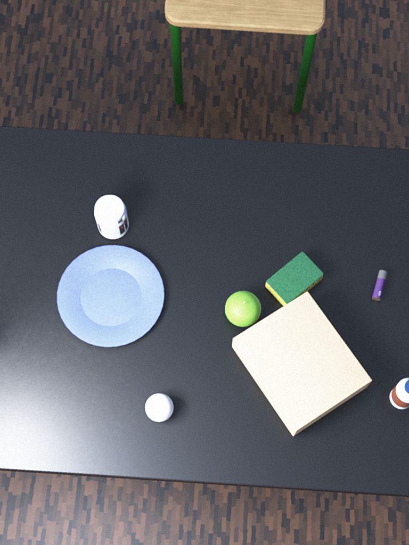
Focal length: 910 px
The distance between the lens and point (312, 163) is 2.06m.
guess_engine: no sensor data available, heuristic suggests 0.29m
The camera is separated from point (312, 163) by 2.06m.
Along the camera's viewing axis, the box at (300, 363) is 1.83m out.
